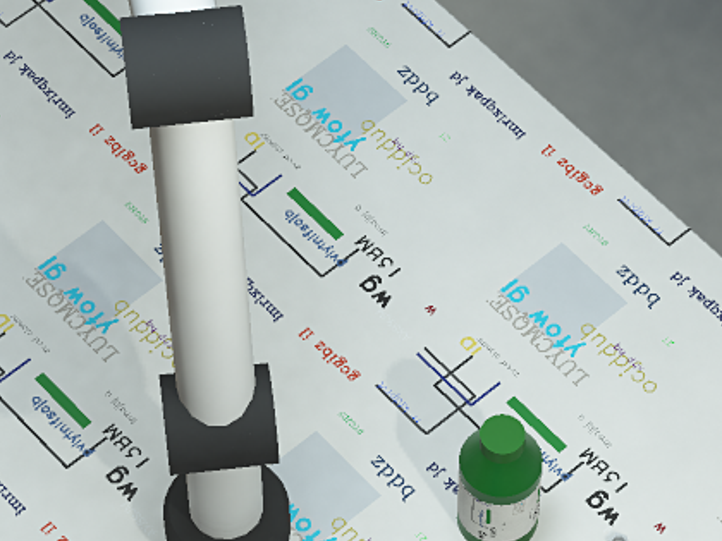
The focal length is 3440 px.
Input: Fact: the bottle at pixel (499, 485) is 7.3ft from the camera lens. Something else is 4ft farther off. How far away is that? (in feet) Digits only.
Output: 11.3
